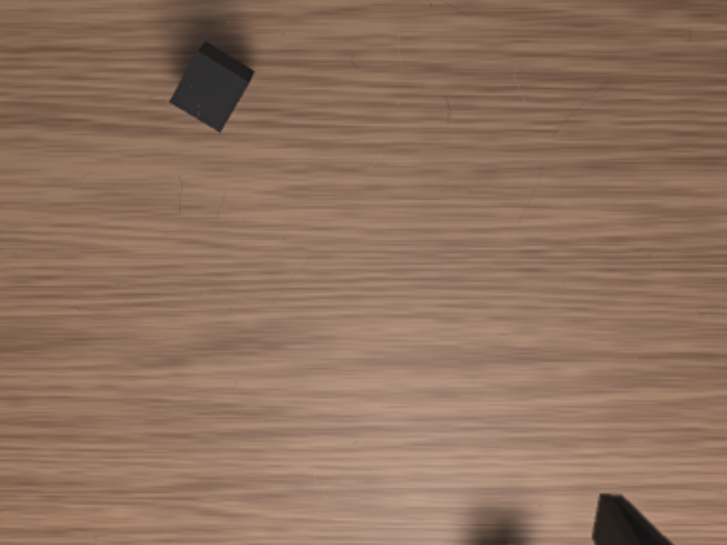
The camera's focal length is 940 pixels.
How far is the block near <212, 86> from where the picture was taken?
Depth: 14.2 in.
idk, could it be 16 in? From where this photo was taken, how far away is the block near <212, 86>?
It's roughly 14.2 in from the lens.
